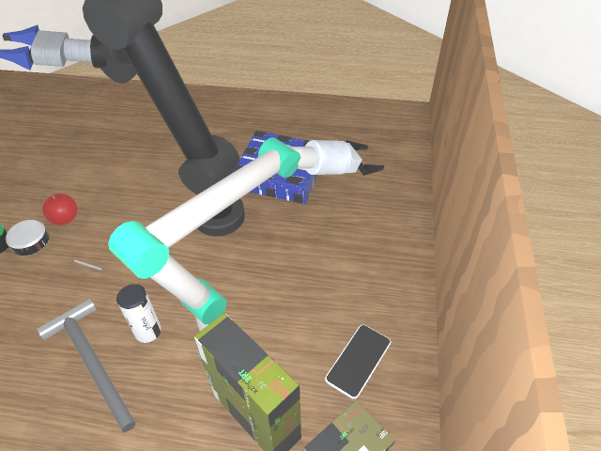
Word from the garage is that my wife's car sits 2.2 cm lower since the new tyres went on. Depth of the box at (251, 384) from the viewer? Close to 72.4 cm.
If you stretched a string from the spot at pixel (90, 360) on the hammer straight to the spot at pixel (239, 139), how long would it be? 70.4 cm
